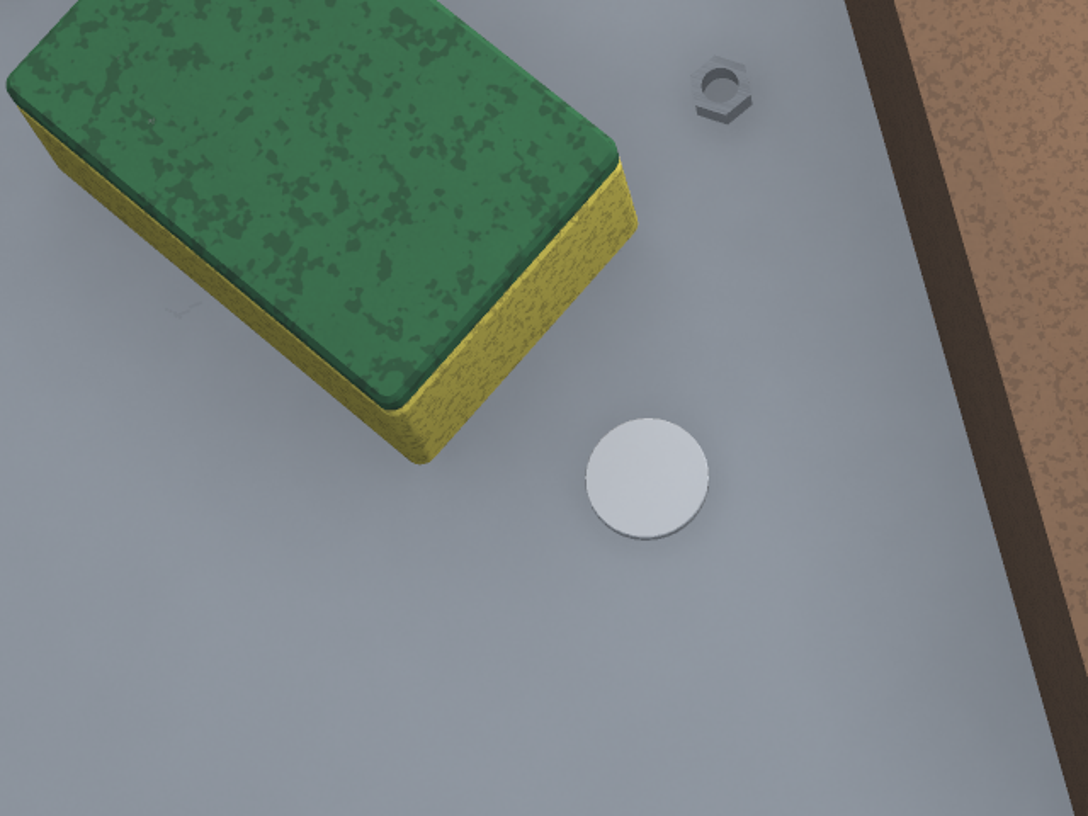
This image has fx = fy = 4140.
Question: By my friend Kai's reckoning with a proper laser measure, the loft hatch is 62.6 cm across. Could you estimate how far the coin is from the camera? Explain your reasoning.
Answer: Actual size ≈ 2.1 cm
Edge pixels: (585, 479), (708, 479)
Apparent size = 708 - 585 = 123 px
Depth = focal length × actual size / apparent size = 4140 × 2.1 / 123 = 70.7 cm
